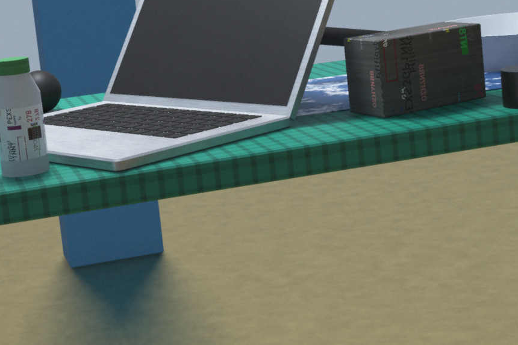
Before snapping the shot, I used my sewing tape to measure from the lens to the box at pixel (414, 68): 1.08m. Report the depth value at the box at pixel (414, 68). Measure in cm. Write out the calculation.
Distance = 108.0 cm (as stated)
Answer: 108.0 cm
